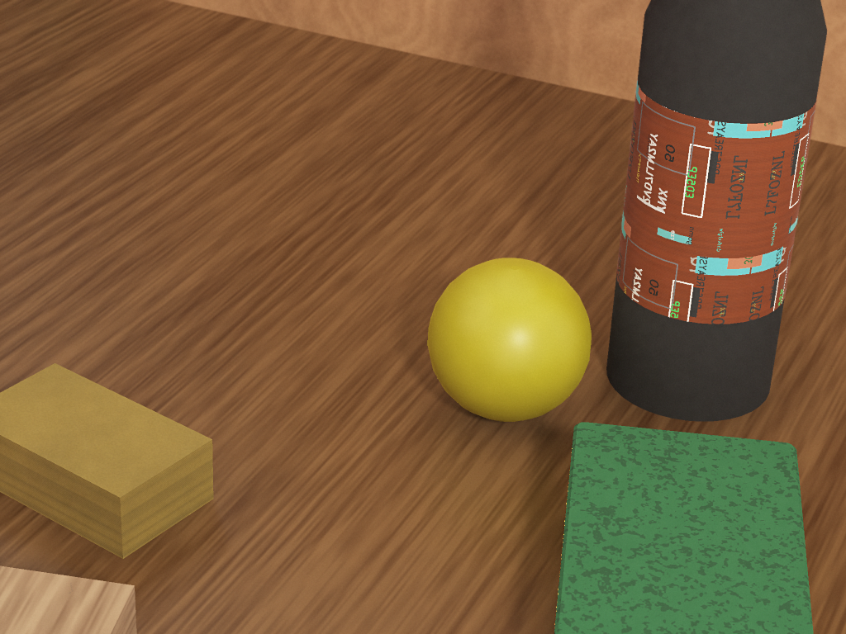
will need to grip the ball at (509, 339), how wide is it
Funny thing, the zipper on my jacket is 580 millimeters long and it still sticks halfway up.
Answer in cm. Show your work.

Distance: about 63.5 cm
Edges: (431, 357), (589, 322)
Span in the image = sqrt((589 - 431)^2 + (357 - 322)^2) = 162 px
Focal length: about 1860 px
Real span = distance * span in the image / focal length = 63.5 * 162 / 1860 = 5.5 cm
